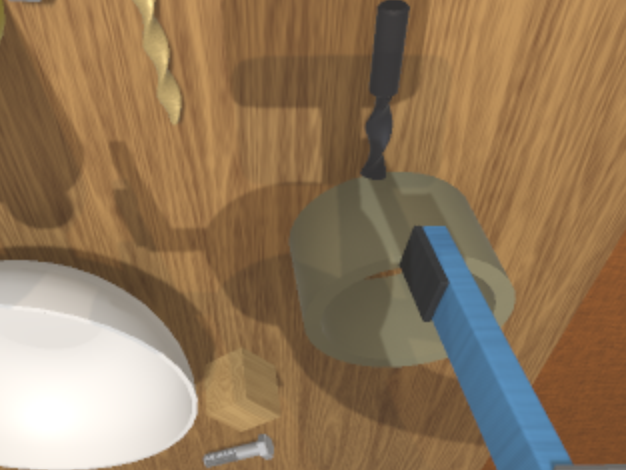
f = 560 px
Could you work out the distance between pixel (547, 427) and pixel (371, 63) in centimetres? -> about 16.3 centimetres
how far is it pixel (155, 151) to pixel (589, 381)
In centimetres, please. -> about 245.6 centimetres
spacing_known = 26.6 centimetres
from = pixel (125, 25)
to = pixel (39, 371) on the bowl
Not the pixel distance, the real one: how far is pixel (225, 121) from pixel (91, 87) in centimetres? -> about 6 centimetres
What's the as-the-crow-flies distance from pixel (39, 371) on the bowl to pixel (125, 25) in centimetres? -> 26.6 centimetres
